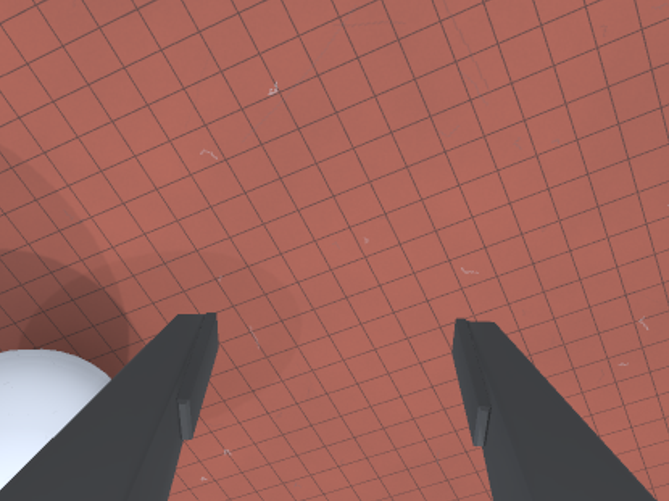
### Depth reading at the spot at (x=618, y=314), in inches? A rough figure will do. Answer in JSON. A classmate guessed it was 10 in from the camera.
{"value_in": 8}

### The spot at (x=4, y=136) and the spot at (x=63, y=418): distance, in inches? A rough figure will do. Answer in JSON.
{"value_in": 3}

